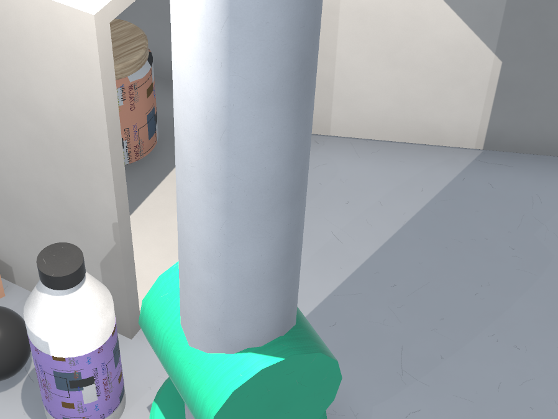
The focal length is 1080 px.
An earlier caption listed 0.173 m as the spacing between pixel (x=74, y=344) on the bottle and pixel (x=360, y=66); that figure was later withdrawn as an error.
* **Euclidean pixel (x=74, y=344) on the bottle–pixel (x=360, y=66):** 0.391 m
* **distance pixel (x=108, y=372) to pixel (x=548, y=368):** 0.337 m
